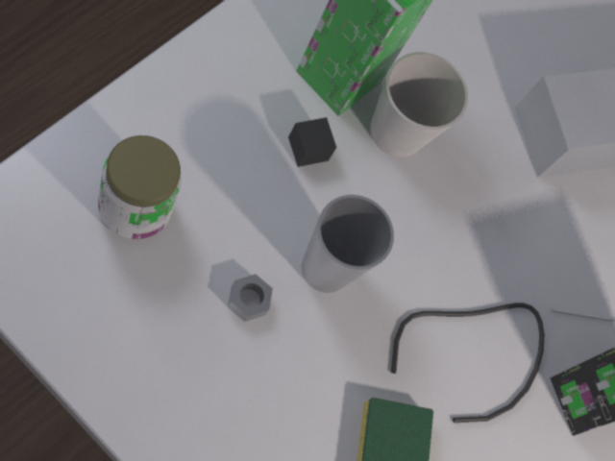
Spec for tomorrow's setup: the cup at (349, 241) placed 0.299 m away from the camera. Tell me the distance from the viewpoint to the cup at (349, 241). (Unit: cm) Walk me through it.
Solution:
Actual size ≈ 7.0 cm
Edge pixels: (322, 210), (363, 273)
Apparent size = √((363 - 322)² + (273 - 210)²) = 75 px
Focal length ≈ 1040 px
Distance = focal length · actual size / apparent size = 1040 · 7.0 / 75 = 97.1 cm
